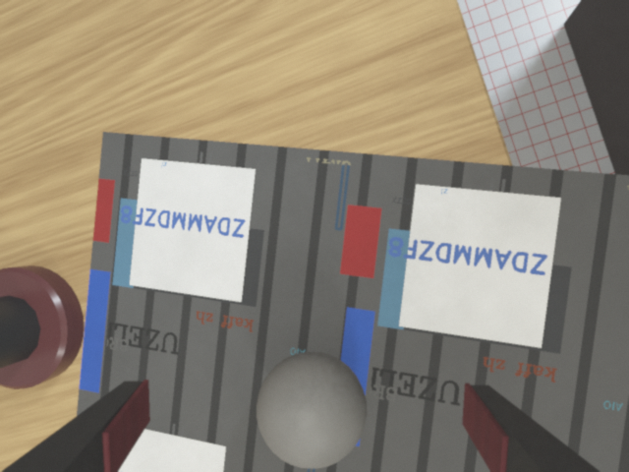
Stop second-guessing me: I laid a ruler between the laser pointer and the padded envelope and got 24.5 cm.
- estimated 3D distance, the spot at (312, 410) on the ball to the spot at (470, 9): 103.3 cm
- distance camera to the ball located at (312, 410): 26.1 cm
